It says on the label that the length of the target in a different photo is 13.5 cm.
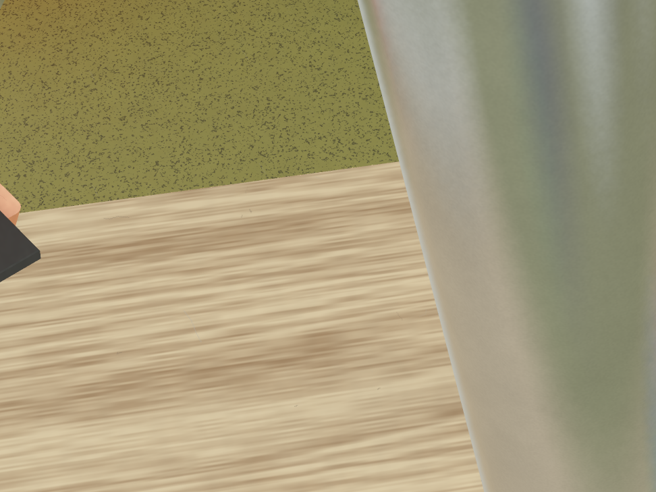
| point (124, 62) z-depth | 207.1 cm |
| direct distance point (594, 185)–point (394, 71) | 5 cm |
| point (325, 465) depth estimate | 81.3 cm |
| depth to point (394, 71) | 25 cm |
